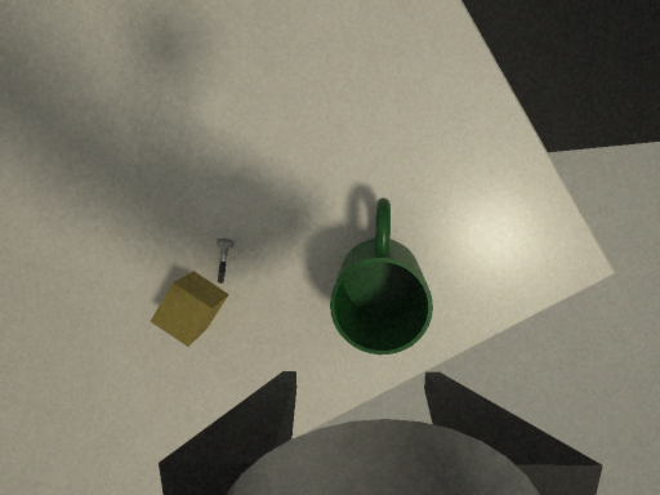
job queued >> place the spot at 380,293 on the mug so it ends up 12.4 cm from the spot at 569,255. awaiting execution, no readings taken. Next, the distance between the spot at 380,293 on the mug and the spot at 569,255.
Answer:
roughly 15.4 cm
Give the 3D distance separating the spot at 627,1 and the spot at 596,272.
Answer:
roughly 38.3 cm
